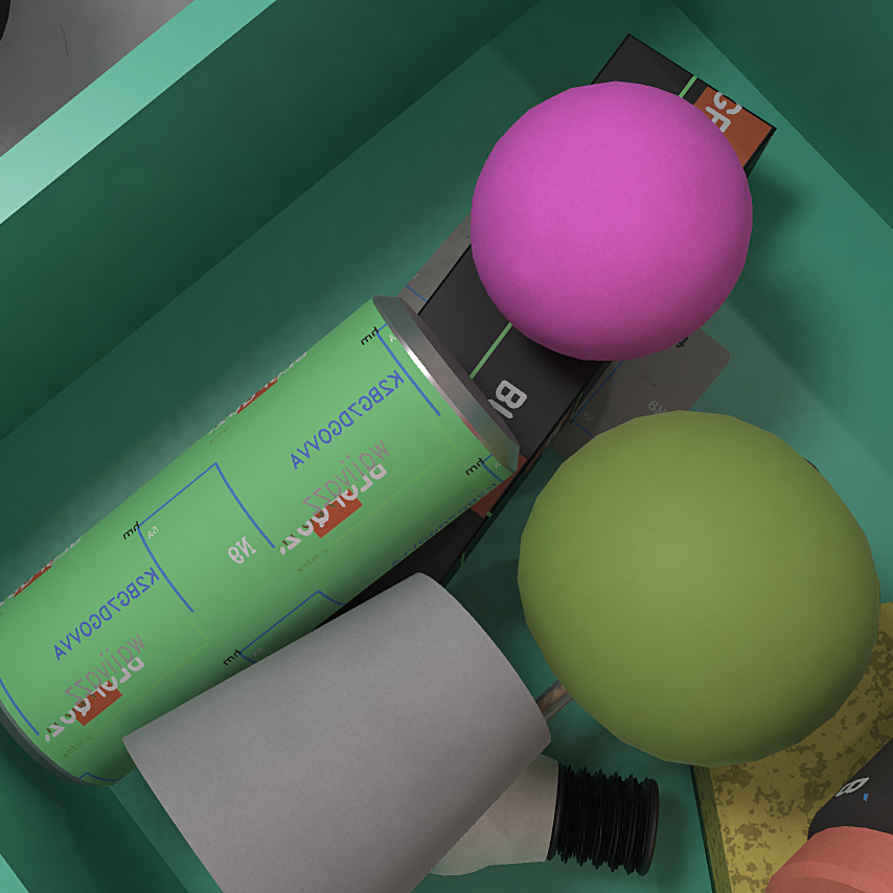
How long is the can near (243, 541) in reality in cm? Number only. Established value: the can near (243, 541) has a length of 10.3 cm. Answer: 10.3
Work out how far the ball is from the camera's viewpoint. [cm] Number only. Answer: 24.7
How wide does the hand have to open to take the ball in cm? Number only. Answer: 4.9
